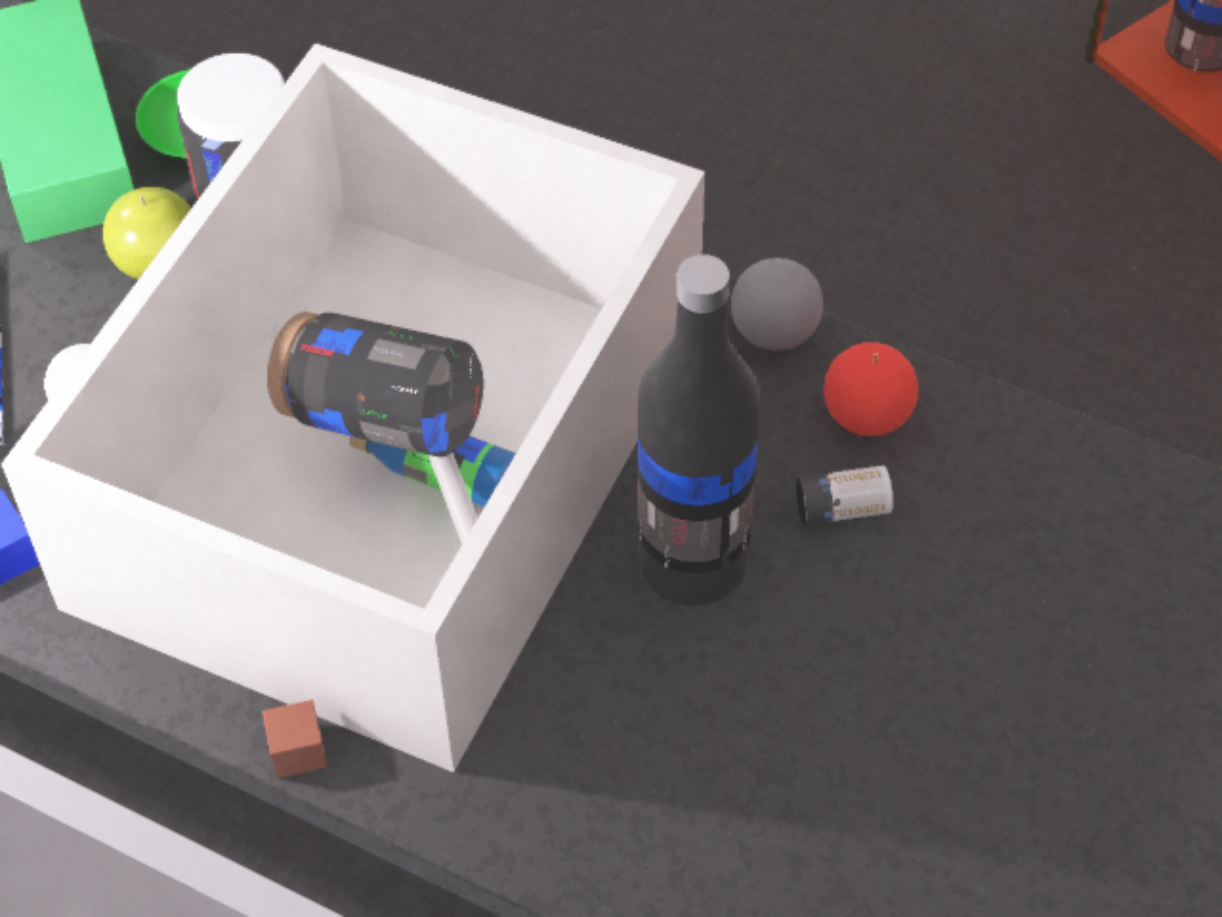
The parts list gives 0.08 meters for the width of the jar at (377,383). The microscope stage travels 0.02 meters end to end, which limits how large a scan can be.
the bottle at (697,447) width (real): 0.08 meters
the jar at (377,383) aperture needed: 0.08 meters
